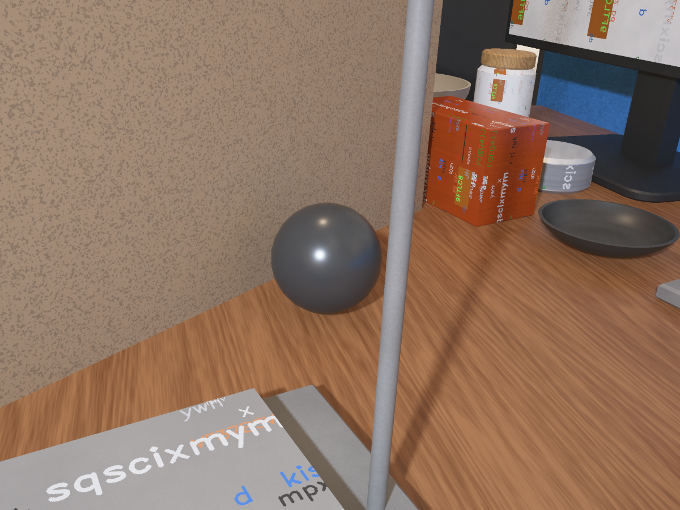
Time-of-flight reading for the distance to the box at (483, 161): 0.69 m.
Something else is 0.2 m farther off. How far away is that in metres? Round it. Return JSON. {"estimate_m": 0.89}
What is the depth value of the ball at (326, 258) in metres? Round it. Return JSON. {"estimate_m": 0.47}
